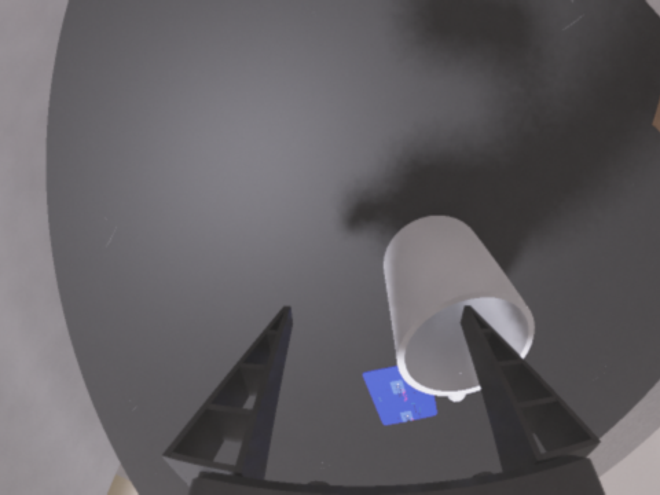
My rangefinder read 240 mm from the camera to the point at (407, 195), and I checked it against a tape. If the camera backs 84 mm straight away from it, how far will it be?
324 mm
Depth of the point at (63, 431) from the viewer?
~640 mm
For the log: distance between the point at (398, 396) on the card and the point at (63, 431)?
~1000 mm
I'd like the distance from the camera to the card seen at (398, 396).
~345 mm
